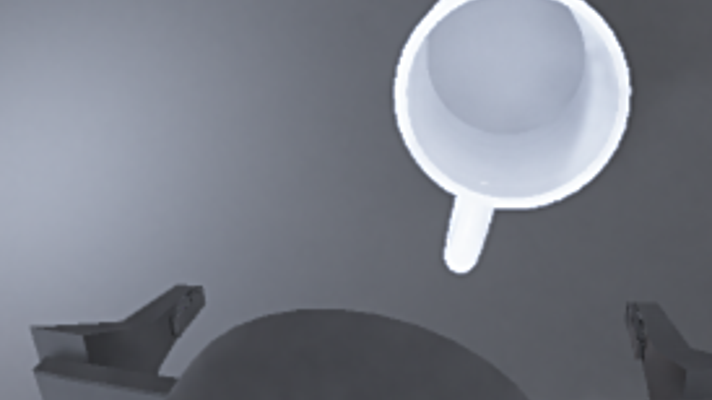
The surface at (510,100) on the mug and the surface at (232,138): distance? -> roughly 11.7 centimeters
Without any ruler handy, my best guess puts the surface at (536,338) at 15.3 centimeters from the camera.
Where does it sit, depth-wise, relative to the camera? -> roughly 30.4 centimeters
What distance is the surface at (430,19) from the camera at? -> roughly 18.9 centimeters
